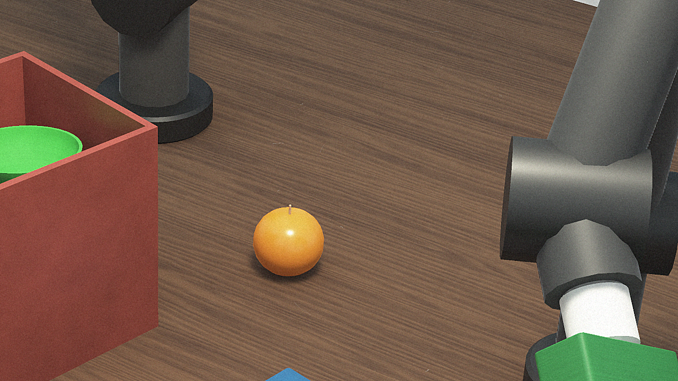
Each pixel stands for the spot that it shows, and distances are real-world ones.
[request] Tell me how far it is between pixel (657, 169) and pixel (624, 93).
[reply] 19.6 cm.
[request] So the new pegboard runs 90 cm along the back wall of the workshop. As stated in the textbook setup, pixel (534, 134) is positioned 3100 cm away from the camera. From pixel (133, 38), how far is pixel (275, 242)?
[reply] 36 cm.
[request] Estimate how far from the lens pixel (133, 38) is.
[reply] 185.4 cm.
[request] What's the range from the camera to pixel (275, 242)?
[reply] 163 cm.
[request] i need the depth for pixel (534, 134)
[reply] I think there's been a mix-up: it looks like 196 cm, not 3100 cm.
